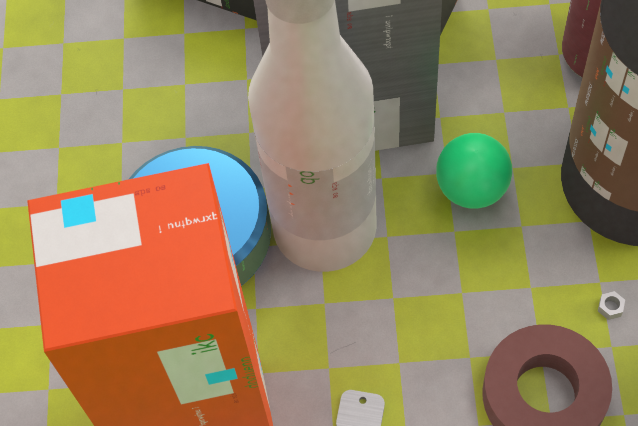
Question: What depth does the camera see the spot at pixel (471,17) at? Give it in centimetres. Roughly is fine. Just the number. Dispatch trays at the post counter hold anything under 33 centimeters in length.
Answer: 78

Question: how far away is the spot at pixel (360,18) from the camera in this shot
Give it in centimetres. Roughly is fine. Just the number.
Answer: 62

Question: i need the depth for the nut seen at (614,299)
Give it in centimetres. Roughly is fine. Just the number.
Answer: 68

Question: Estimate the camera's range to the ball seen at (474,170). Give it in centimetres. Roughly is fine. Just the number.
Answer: 68

